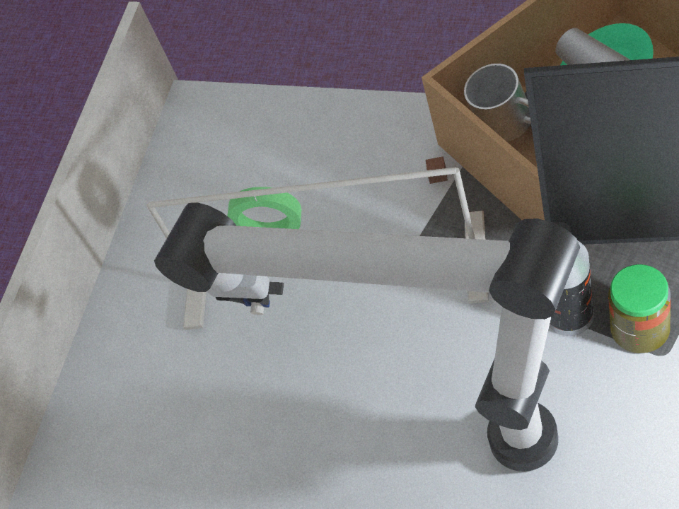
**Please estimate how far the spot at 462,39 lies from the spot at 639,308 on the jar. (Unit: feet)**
4.7 feet.

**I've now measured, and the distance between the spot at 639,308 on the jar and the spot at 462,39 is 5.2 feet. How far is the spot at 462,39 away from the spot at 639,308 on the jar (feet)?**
5.2 feet.

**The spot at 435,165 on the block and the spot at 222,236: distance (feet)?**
2.3 feet.

